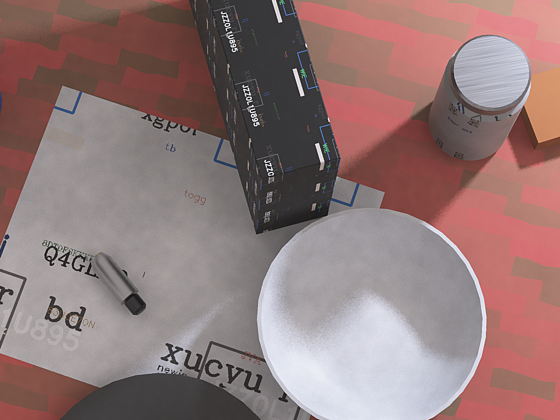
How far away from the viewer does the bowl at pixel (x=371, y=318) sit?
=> 1.41 m.
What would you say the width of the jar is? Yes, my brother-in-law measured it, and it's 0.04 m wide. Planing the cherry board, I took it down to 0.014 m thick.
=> 0.04 m.
